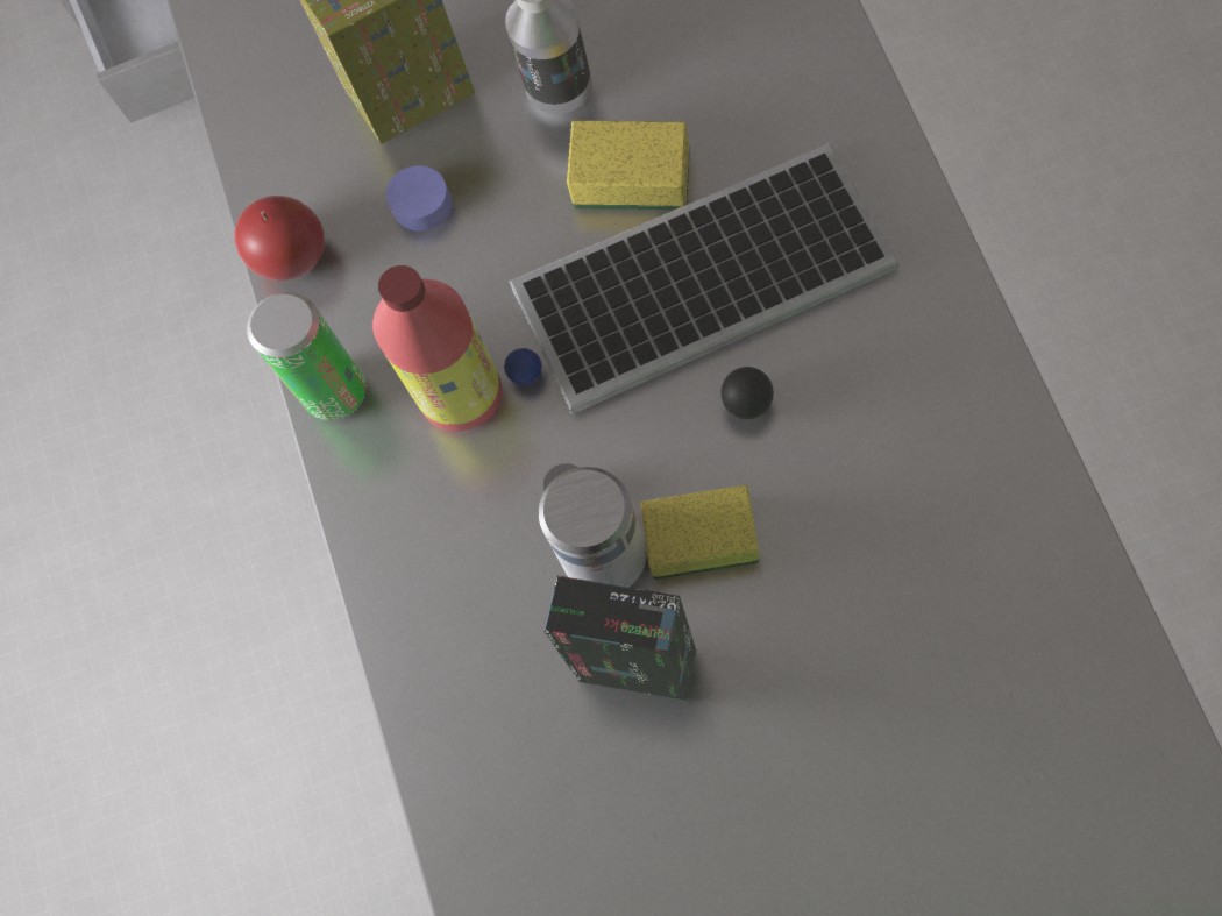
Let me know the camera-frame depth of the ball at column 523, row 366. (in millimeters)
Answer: 1199 mm
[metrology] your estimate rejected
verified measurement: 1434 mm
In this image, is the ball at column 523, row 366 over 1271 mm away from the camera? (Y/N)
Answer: Y
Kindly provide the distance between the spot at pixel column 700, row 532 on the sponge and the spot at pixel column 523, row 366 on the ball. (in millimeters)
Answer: 244 mm
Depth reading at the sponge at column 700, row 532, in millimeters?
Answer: 1372 mm
